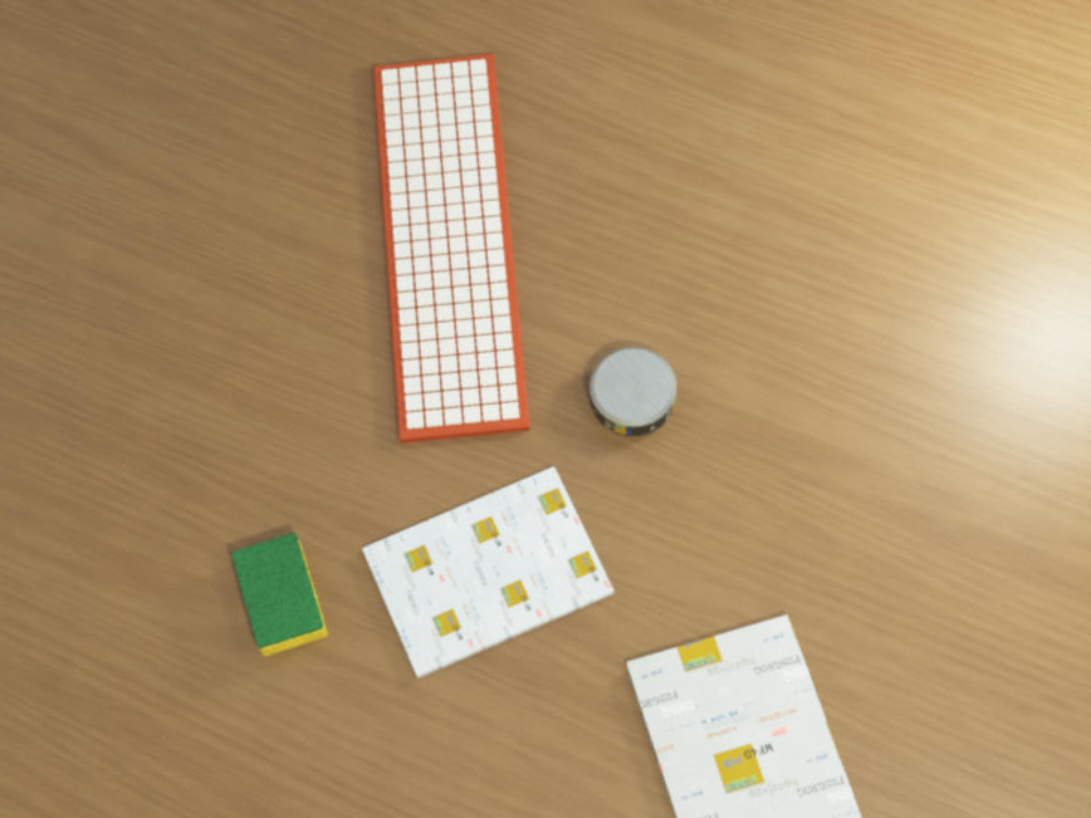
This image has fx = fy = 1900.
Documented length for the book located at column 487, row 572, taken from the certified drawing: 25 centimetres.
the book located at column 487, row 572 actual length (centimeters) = 25
